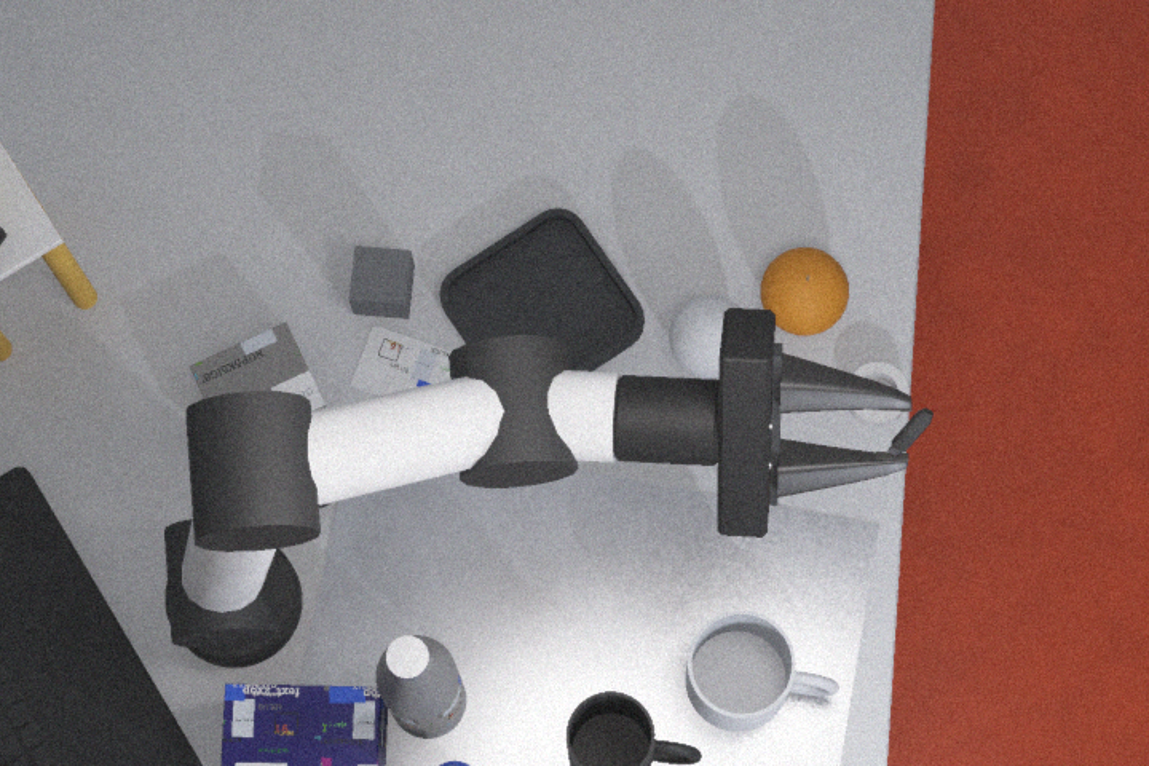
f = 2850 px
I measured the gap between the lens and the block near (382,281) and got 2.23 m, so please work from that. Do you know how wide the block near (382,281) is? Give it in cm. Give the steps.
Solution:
Depth = 223.0 cm (given)
Opposite edges: (352, 279), (412, 285)
Size in the image = √((412 − 352)² + (285 − 279)²) = 60 px
Real size = depth × size in the image ÷ focal length = 223.0 × 60 ÷ 2850 = 4.7 cm
